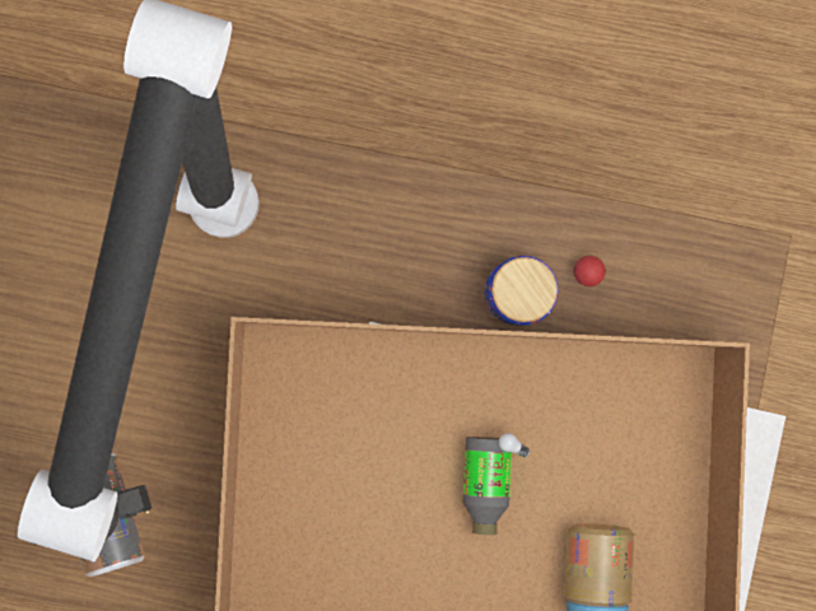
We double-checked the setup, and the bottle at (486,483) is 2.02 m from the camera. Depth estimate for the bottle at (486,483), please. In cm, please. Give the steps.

Depth = 202.0 cm (your figure)
Answer: 202.0 cm
